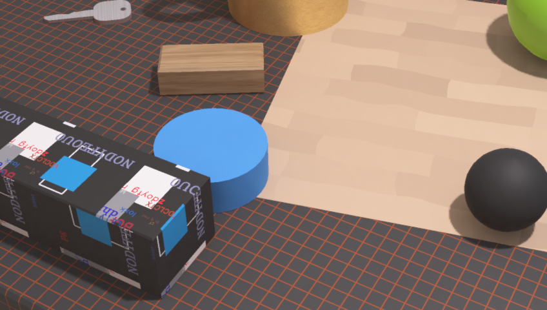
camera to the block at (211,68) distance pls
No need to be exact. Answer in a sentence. The depth of the block at (211,68) is 48 centimeters.
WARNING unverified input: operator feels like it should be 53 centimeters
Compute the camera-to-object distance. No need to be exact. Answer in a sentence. The block at (211,68) has a depth from the camera of 48 centimeters.
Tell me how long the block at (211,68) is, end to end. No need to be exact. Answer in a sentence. Along its longest axis, the block at (211,68) measures 6 centimeters.
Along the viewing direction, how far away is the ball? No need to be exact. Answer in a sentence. The ball sits 38 centimeters from the camera.
